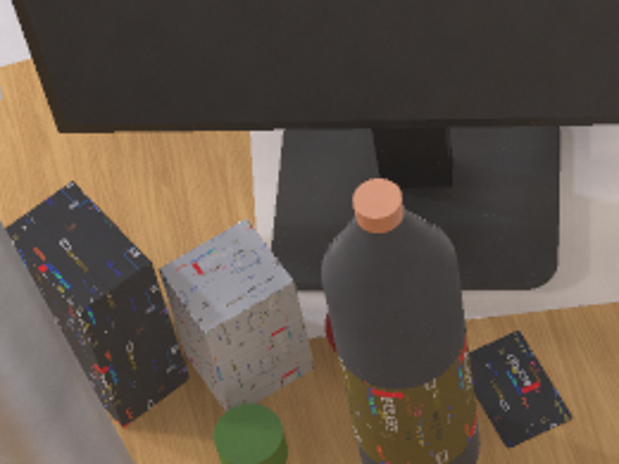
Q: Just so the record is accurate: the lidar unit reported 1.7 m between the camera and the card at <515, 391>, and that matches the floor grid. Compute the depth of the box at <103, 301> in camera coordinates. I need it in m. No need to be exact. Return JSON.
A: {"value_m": 1.6}
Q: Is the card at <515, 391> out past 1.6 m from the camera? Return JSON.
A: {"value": true}
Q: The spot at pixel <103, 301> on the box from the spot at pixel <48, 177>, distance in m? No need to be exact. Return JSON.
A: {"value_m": 0.3}
